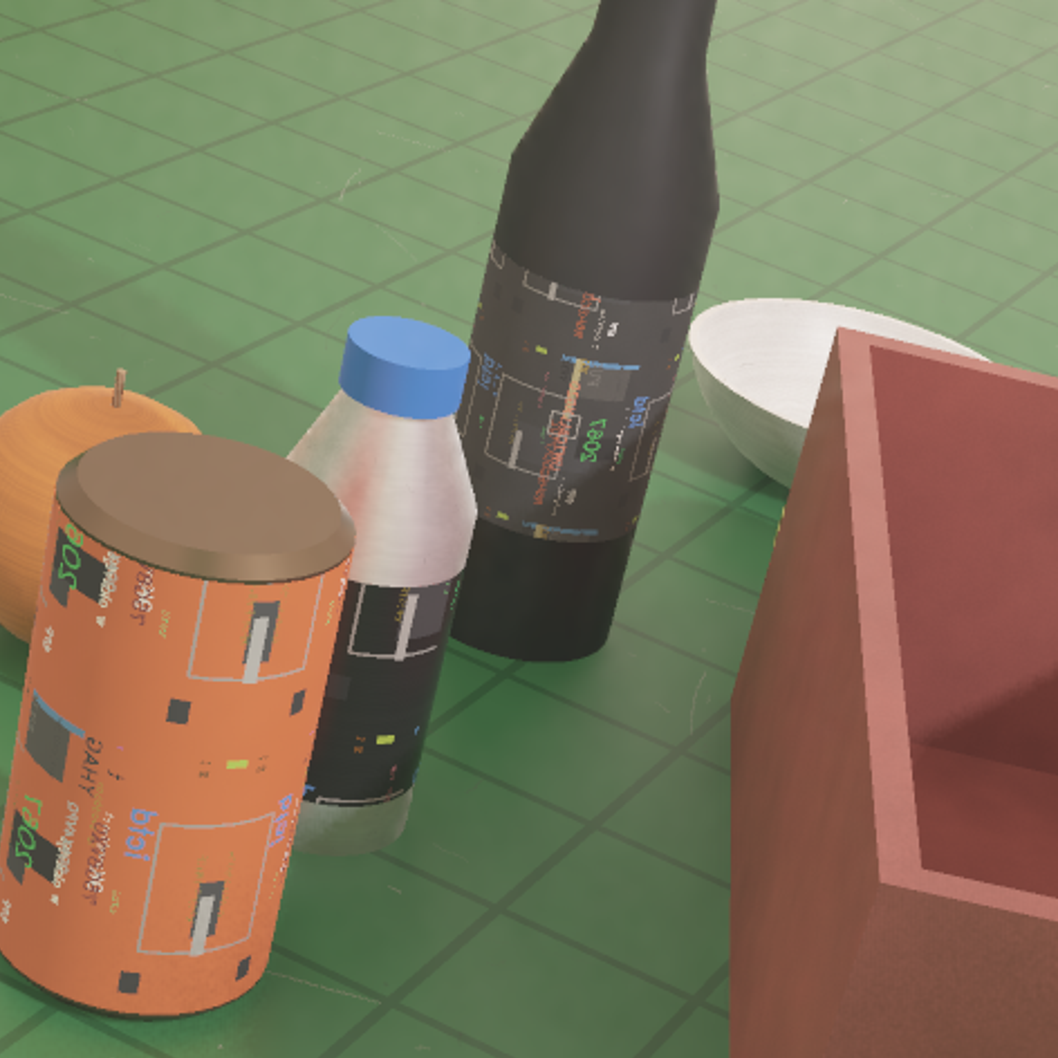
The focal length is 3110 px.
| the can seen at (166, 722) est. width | 6.4 centimeters |
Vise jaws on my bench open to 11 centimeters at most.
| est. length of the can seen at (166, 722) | 13.3 centimeters |
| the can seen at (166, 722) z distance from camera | 67.1 centimeters |
